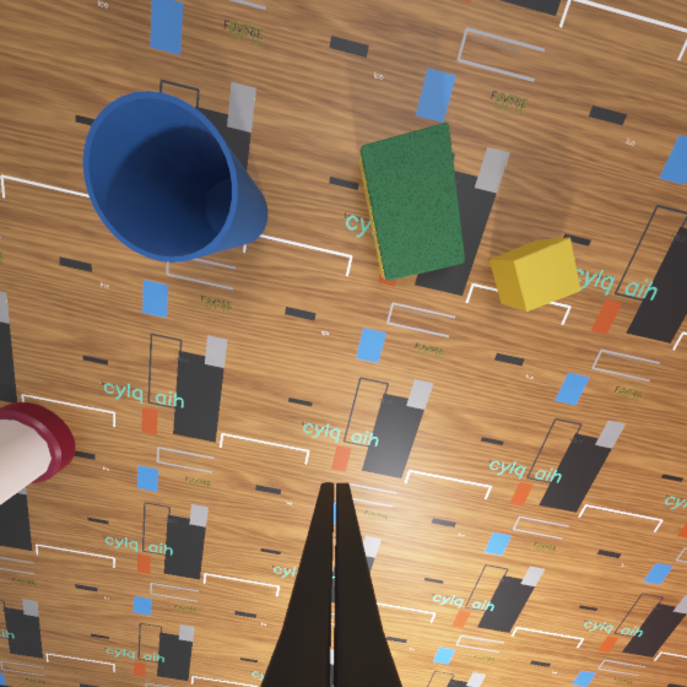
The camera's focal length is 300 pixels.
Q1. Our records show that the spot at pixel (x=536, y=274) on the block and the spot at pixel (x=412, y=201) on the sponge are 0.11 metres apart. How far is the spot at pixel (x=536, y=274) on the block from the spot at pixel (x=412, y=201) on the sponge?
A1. Straight line: 0.11 metres.

